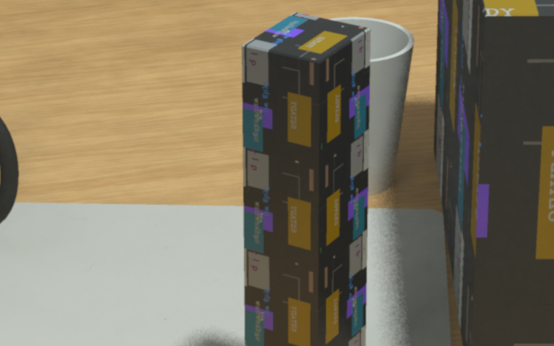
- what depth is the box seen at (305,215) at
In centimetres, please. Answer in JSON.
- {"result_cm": 99}
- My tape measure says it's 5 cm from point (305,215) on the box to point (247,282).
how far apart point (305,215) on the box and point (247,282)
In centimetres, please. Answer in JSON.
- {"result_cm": 5}
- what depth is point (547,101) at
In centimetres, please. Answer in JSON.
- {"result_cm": 95}
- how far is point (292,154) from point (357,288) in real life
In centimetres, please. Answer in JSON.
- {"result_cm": 9}
